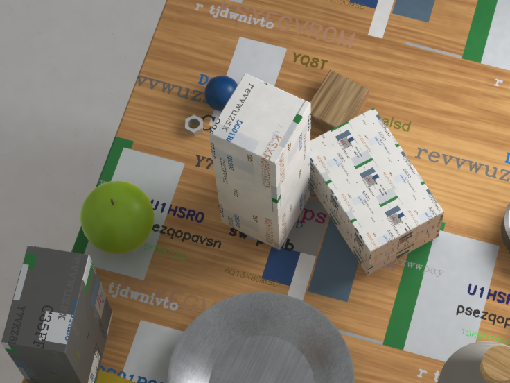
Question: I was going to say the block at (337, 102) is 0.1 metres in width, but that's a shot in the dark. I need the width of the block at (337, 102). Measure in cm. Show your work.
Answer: Depth ≈ 149.7 cm
Edges: (316, 92), (355, 116)
Apparent size = √((355 - 316)² + (116 - 92)²) = 46 px
Focal length ≈ 1350 px
Real size = depth × apparent size / focal length = 149.7 × 46 / 1350 = 5.1 cm
